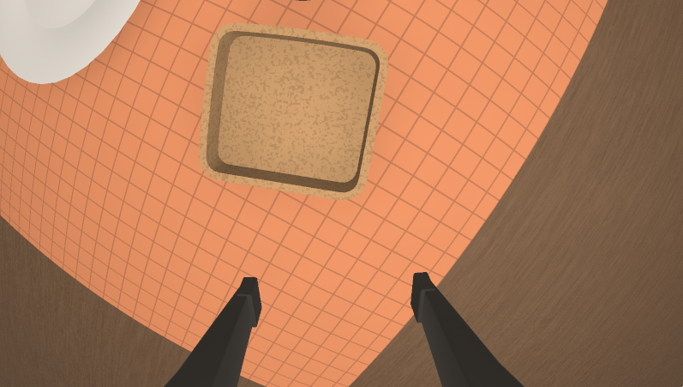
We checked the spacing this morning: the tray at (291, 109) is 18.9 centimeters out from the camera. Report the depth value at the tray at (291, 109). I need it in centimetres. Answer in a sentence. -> Seen from the camera, the tray at (291, 109) lies at a depth of 18.9 centimeters.
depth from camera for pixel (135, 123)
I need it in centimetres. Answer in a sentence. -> The range from the camera to pixel (135, 123) is 19.2 centimeters.
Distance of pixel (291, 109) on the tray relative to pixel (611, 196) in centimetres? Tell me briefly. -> Straight-line distance, pixel (291, 109) on the tray to pixel (611, 196): 131.2 centimeters.
